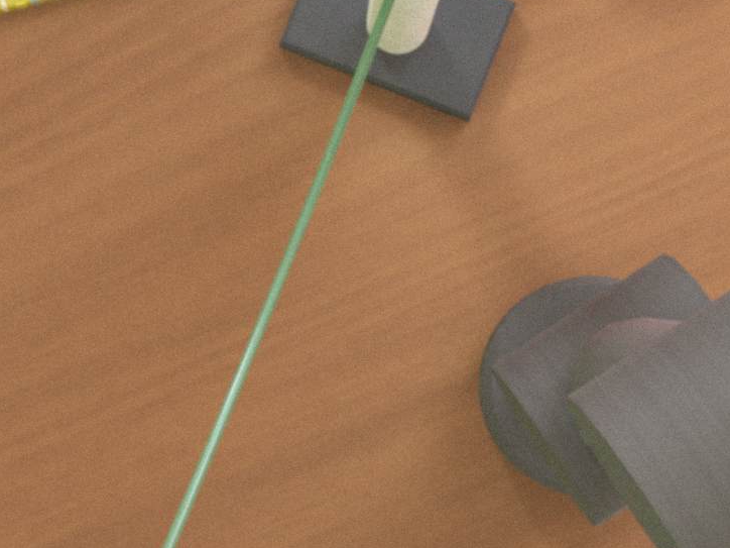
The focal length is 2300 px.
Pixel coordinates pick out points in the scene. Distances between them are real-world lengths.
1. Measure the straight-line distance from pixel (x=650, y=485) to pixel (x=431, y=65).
46 centimetres.
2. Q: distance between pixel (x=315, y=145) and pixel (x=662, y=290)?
24 centimetres.
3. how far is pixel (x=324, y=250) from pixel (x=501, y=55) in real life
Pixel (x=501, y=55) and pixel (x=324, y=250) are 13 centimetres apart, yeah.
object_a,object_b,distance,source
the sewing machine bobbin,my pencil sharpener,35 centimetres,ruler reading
13 centimetres.
